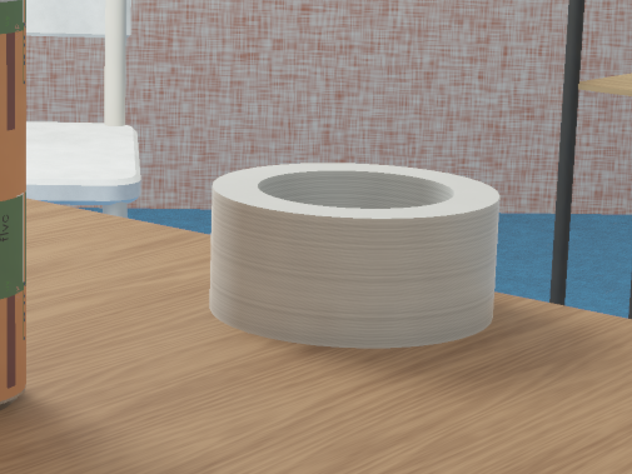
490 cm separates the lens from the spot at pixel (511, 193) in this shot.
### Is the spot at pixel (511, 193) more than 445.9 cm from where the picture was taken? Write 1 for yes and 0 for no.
1

